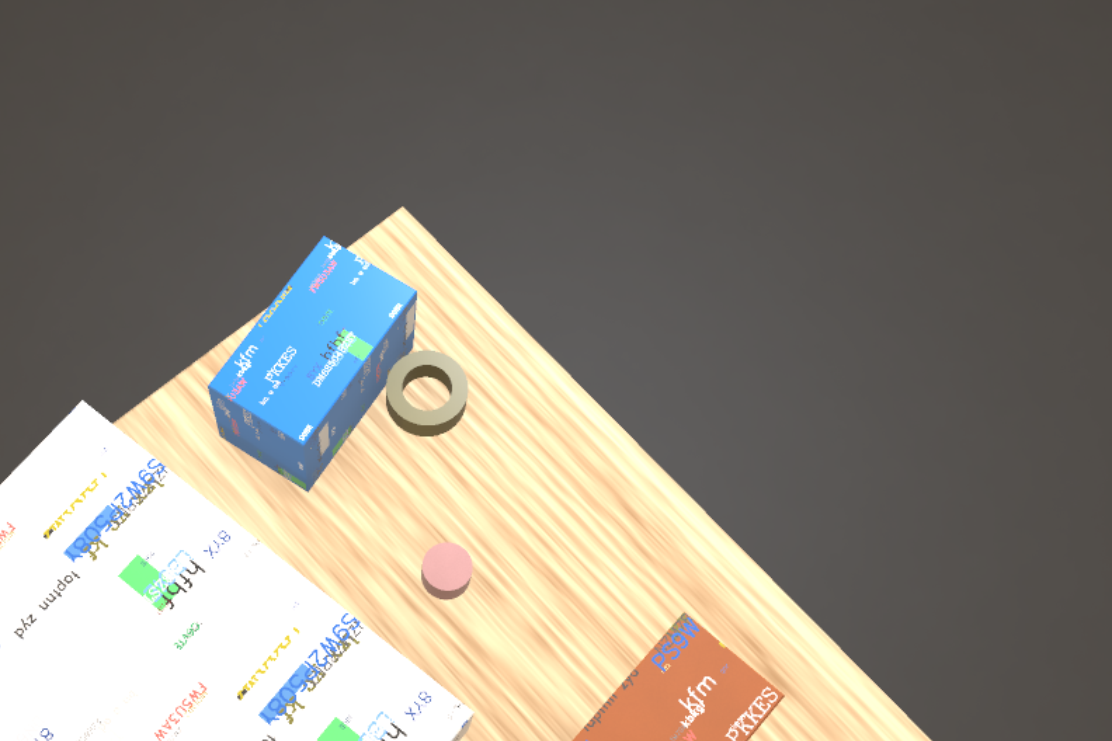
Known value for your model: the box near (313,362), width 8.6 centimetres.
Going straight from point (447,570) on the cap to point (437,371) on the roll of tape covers 13.1 centimetres.
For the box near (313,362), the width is 8.6 centimetres.
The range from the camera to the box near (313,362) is 83.1 centimetres.
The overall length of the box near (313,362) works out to 13.3 centimetres.
